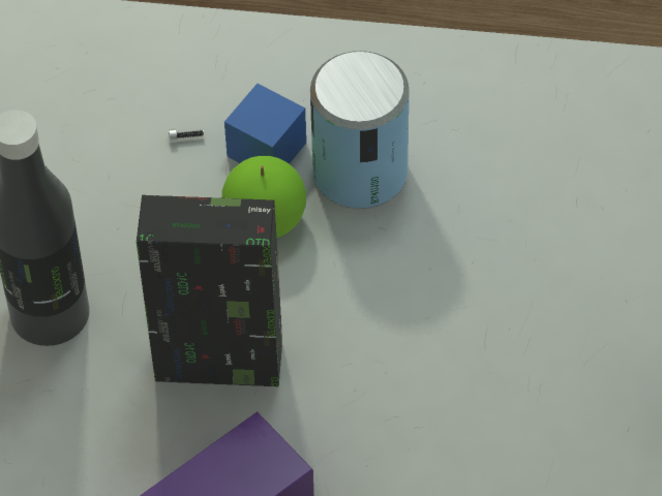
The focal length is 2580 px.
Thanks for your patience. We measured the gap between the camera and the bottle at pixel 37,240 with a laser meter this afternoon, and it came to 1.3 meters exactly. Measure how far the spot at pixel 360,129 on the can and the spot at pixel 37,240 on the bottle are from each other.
I get 0.2 meters.
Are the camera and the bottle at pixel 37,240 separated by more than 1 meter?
Yes
